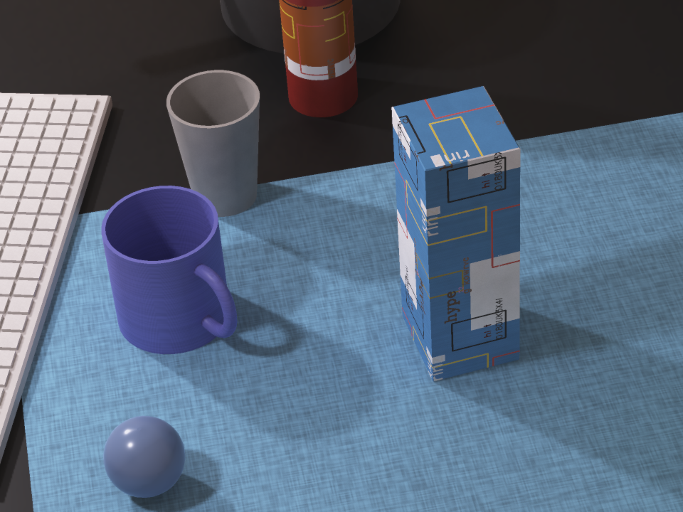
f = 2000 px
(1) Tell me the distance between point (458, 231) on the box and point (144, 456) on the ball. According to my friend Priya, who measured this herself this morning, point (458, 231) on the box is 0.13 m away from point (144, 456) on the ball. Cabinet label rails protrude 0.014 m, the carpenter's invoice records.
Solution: It comes to 0.13 m.
